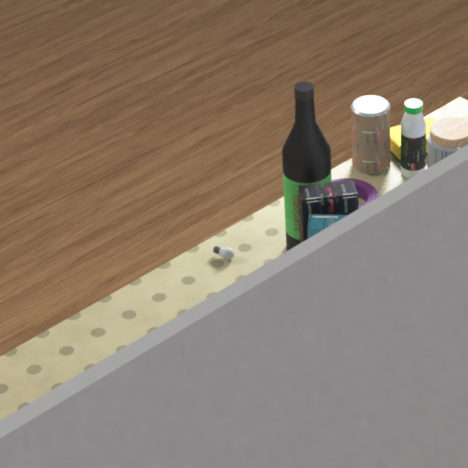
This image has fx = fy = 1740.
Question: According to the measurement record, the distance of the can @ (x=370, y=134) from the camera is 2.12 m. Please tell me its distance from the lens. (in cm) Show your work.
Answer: Distance: about 212.0 cm (your figure)
No estimate is needed, so the answer is 212.0 cm.
